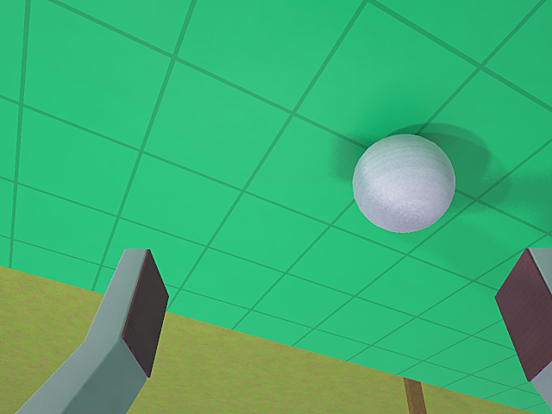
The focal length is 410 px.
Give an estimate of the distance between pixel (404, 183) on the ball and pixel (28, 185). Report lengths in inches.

7.1 inches.

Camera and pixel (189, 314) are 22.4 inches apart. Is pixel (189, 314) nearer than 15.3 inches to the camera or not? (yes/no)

No.

